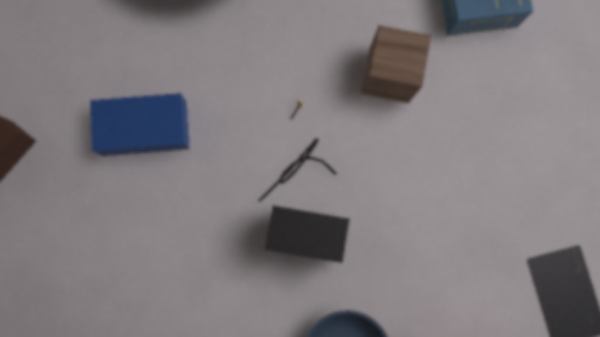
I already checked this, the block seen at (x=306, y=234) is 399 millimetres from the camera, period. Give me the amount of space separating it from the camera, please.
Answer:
399 millimetres
